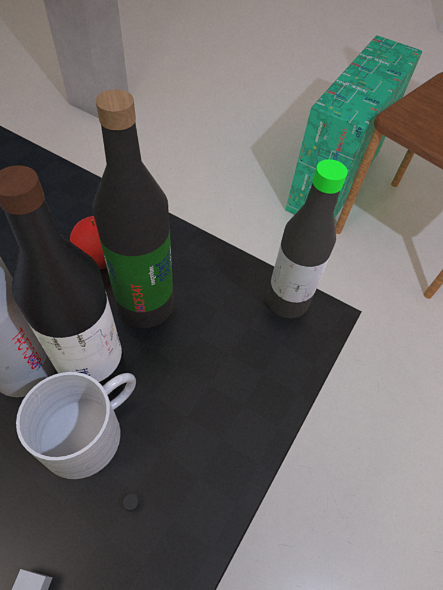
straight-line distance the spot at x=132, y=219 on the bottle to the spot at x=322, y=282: 1142 millimeters
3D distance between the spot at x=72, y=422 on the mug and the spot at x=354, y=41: 2614 millimeters
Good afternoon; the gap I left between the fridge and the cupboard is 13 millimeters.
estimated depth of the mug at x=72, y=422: 502 millimeters
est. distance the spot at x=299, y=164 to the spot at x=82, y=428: 1208 millimeters
